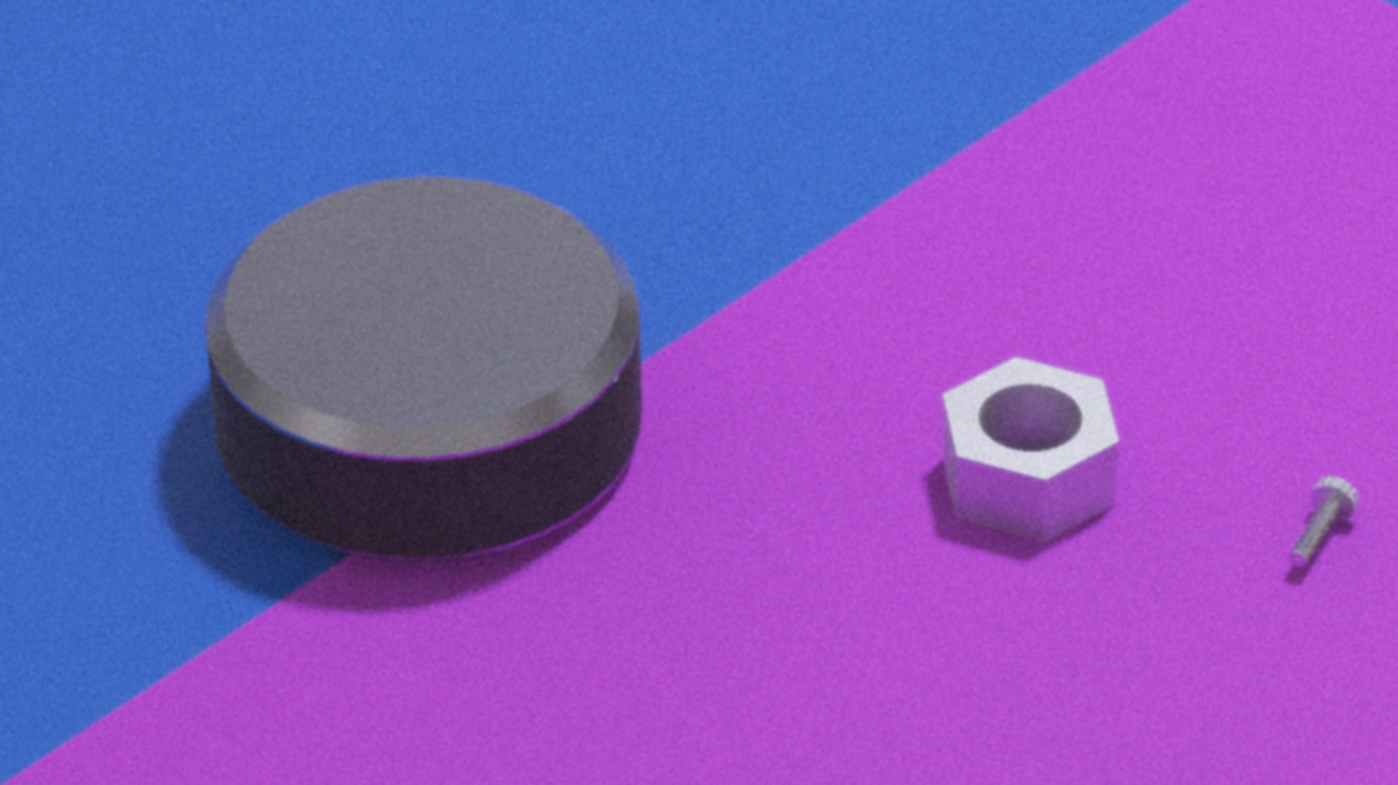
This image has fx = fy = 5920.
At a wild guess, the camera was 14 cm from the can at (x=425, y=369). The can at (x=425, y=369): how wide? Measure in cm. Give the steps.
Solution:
Depth ~ 115.5 cm
Endpoints: (210, 388), (640, 349)
Apparent size = sqrt((640 - 210)**2 + (388 - 349)**2) = 432 px
Real size = depth * apparent size / focal length = 115.5 * 432 / 5920 = 8.4 cm
